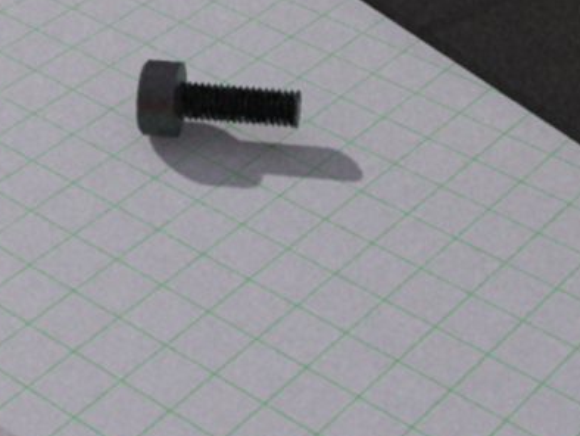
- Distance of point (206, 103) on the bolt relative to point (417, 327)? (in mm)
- about 50mm
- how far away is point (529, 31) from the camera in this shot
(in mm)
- about 282mm
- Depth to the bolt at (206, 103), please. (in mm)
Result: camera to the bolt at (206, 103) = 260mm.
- 260mm
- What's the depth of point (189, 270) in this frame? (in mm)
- about 242mm
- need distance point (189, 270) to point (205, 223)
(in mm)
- about 10mm
